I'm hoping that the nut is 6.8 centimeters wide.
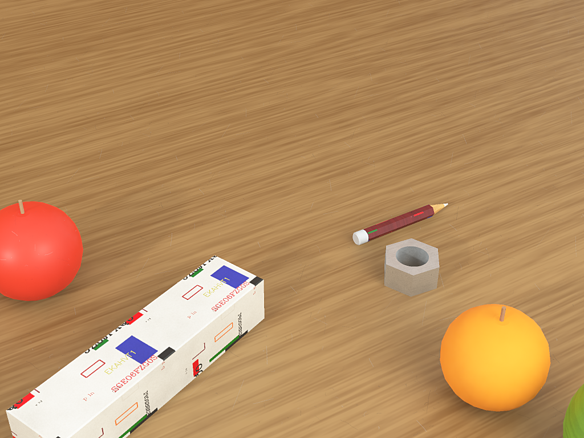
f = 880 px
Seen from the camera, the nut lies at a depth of 63 centimeters.
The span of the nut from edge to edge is 3.9 centimeters.
